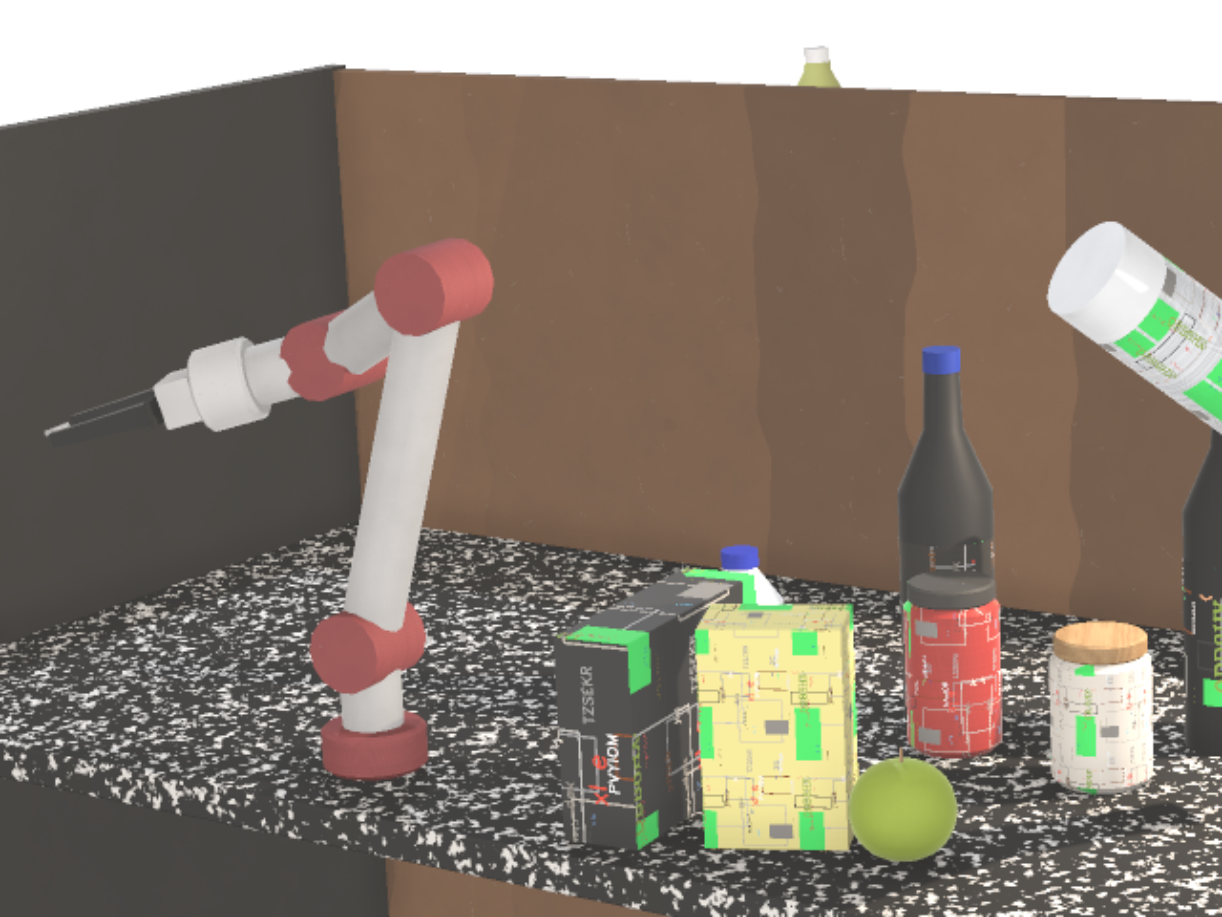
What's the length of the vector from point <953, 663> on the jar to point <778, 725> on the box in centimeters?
Somewhere around 24 centimetres.
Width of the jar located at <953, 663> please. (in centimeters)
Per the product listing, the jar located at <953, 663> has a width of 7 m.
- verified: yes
Roughly 7 centimetres. The 7 m figure must have the wrong number or unit.
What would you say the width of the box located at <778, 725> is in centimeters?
I'd say 11 centimetres.
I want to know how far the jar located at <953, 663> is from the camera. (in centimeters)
Close to 270 centimetres.
